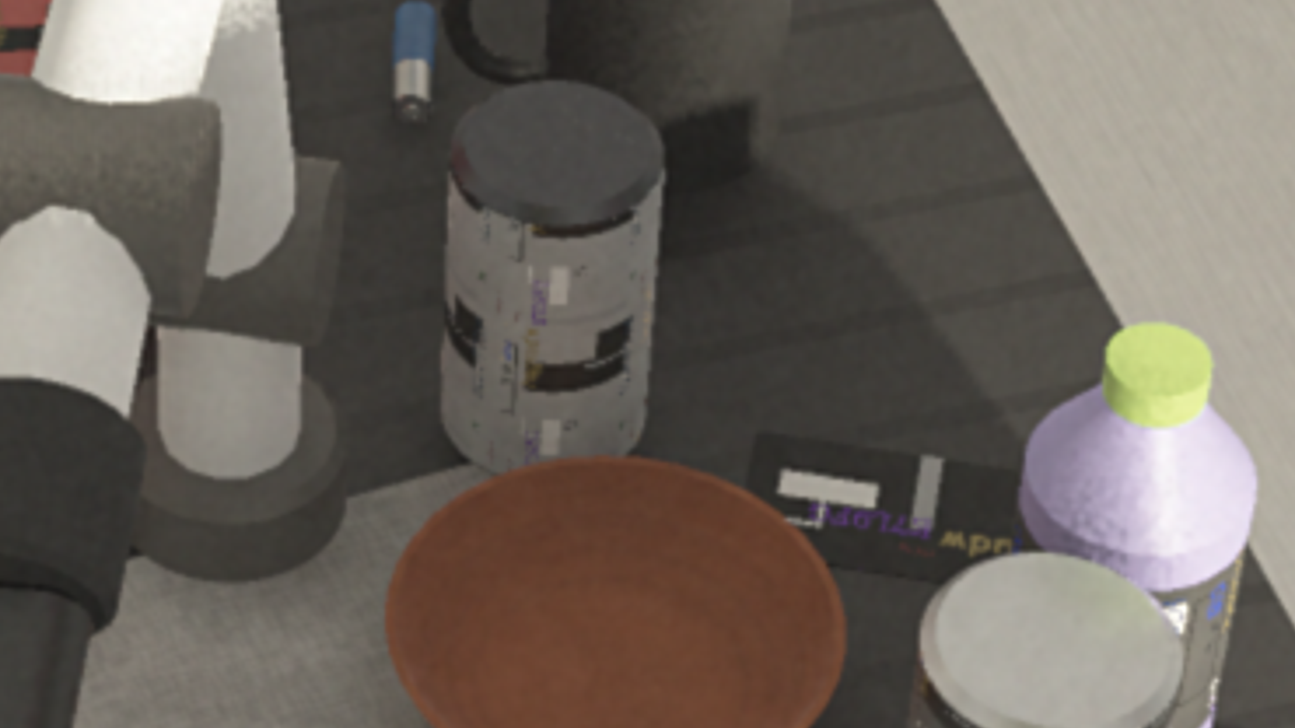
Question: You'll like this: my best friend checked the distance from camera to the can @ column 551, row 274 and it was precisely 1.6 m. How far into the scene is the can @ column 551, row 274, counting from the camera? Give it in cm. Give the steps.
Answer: Depth = 160.0 cm (your figure)
There's nothing to calculate: the depth is 160.0 cm.
